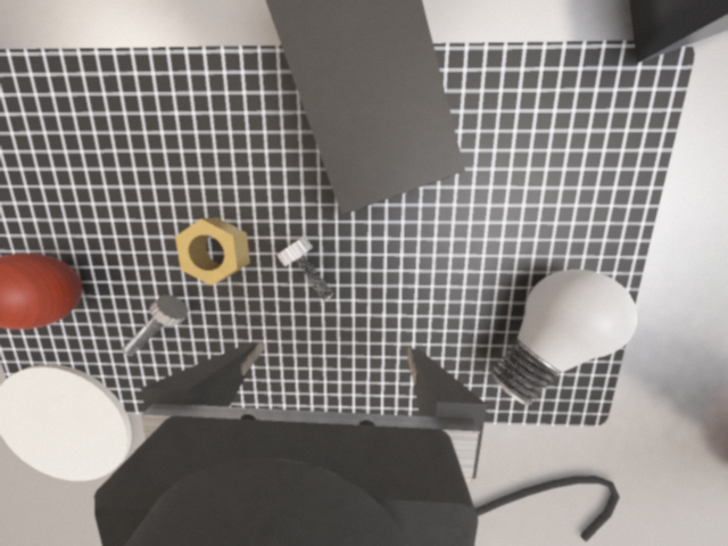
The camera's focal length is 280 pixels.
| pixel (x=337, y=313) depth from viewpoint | 17.8 cm |
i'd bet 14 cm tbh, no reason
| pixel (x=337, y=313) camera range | 17.8 cm |
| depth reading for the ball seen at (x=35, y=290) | 14.6 cm |
